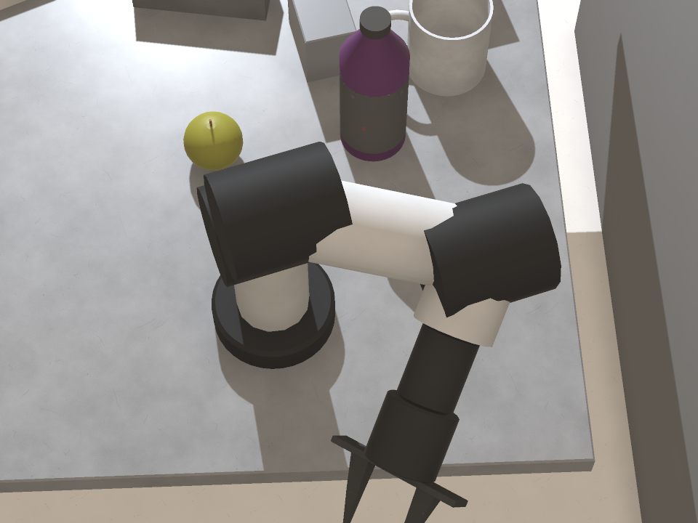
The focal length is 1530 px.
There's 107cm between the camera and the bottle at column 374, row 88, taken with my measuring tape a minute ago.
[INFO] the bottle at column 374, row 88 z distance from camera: 107cm.
